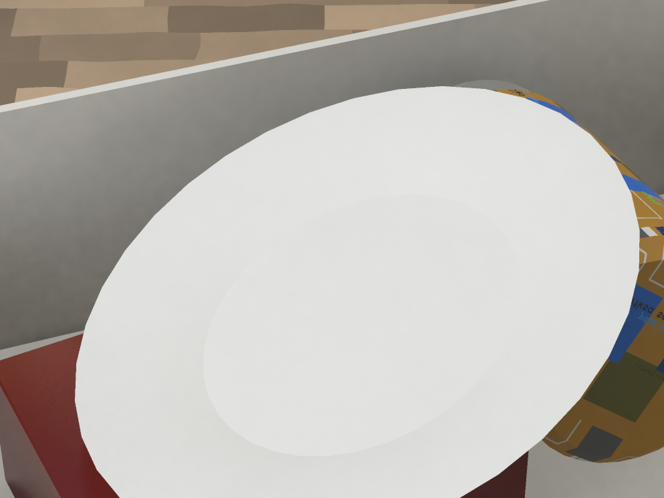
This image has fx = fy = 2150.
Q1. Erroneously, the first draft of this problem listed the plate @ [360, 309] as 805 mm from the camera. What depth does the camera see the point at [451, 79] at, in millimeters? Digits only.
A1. 865

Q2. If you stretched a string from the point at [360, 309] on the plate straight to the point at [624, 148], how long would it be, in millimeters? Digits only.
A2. 232

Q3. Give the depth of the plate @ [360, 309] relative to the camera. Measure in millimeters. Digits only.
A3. 732

